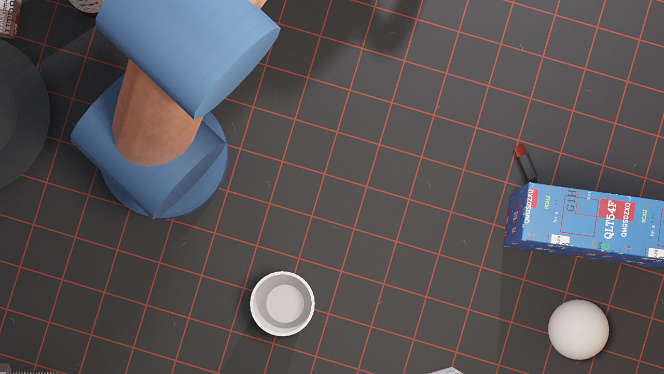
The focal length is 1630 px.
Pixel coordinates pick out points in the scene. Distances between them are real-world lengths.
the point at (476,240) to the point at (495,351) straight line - 13 cm
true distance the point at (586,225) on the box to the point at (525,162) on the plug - 21 cm
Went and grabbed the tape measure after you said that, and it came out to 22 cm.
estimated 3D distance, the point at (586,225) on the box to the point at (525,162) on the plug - 22 cm
